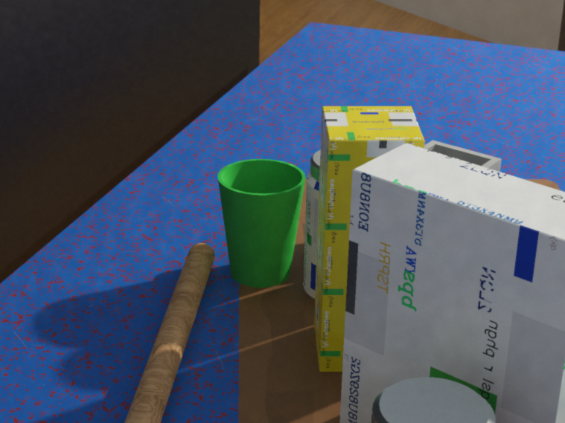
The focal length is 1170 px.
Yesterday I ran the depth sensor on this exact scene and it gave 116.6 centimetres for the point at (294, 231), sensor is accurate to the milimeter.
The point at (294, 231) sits 116.6 centimetres from the camera.
